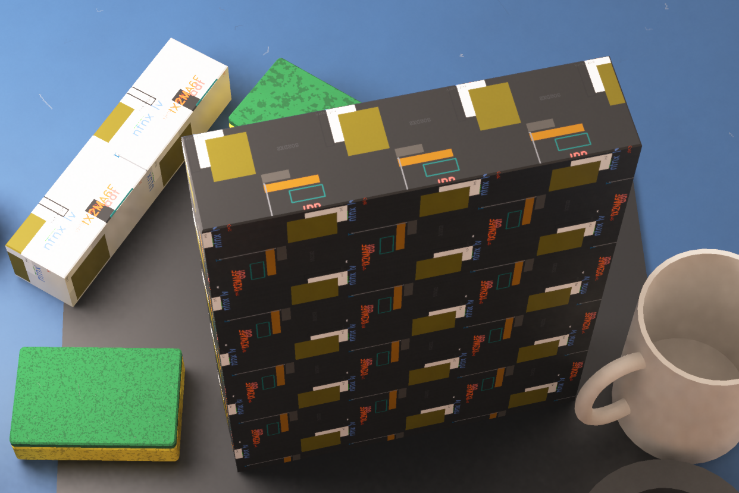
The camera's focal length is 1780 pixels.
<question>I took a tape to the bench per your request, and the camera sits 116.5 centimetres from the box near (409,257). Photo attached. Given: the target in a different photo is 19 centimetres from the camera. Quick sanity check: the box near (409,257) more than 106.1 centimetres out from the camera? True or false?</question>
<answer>True.</answer>
